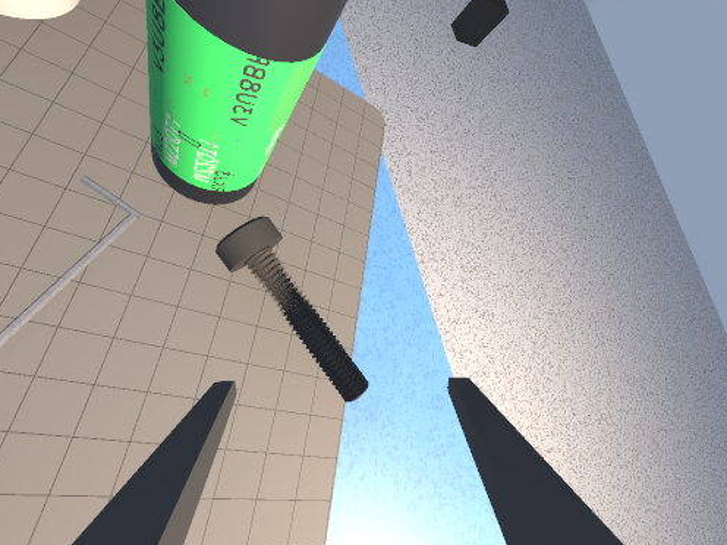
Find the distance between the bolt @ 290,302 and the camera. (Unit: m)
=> 0.153 m
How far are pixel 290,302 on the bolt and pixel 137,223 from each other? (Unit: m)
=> 0.079 m
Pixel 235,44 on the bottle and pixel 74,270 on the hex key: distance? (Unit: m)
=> 0.11 m
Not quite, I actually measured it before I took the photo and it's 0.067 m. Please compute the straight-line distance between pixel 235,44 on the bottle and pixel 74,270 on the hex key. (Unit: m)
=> 0.067 m
